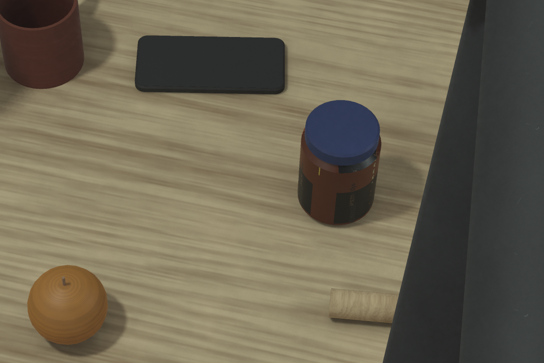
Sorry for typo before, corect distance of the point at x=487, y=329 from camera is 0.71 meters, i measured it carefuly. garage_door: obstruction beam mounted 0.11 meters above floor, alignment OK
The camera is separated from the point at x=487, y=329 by 0.71 meters.
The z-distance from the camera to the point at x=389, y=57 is 1.722 meters.
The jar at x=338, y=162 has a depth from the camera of 1.475 meters.
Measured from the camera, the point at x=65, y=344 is 1.437 meters away.
